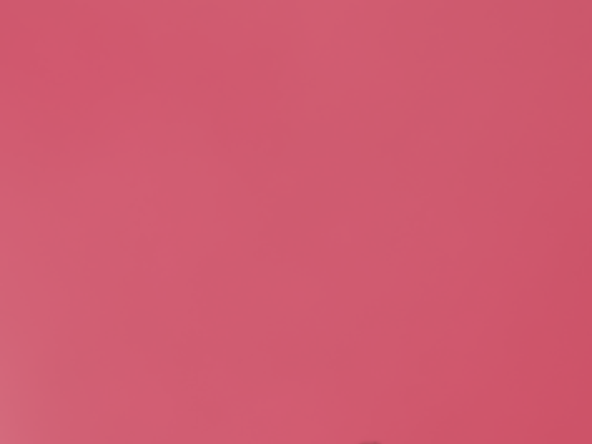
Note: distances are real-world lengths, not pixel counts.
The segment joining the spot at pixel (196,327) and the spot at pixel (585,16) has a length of 86 millimeters.
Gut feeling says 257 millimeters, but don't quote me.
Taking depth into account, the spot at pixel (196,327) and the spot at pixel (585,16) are 86 millimeters apart.
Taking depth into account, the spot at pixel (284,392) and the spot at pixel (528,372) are 49 millimeters apart.
